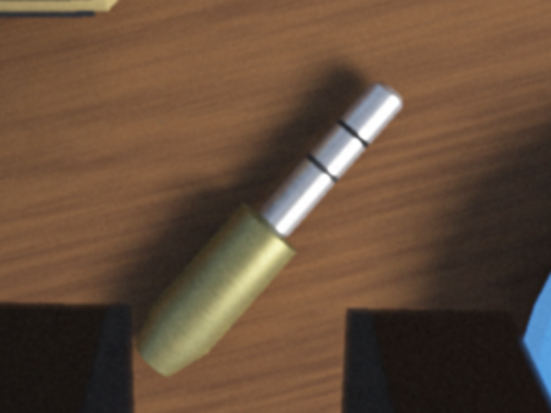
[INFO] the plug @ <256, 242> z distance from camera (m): 0.159
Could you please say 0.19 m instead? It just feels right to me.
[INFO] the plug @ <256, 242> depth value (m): 0.159
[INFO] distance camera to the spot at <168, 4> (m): 0.162
